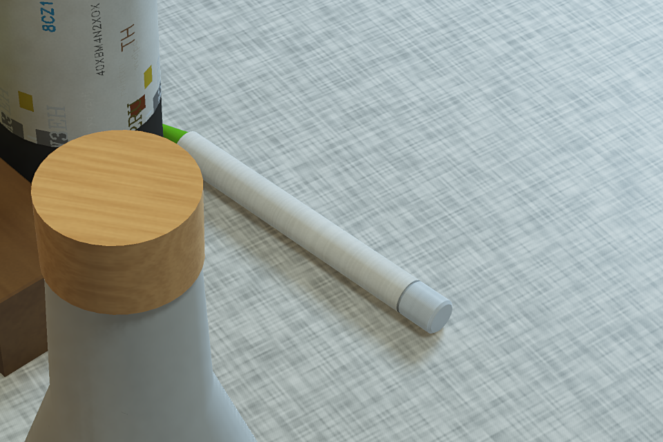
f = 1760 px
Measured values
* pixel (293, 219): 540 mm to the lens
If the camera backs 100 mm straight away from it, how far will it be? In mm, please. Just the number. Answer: 640
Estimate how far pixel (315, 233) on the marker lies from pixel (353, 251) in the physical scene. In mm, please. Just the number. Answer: 14
